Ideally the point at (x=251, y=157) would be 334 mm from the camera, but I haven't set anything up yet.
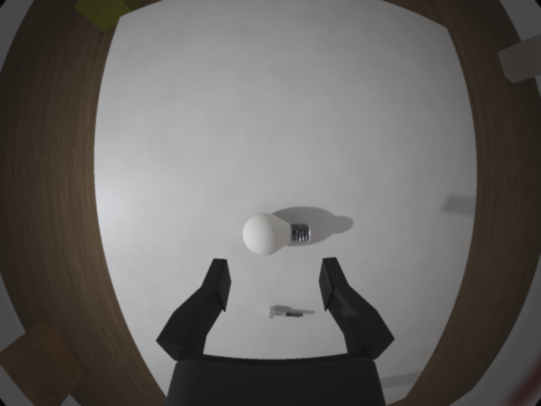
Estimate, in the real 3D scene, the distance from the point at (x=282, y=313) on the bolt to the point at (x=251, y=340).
around 95 mm

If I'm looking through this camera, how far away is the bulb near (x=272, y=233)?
around 241 mm

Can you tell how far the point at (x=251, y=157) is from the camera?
around 281 mm

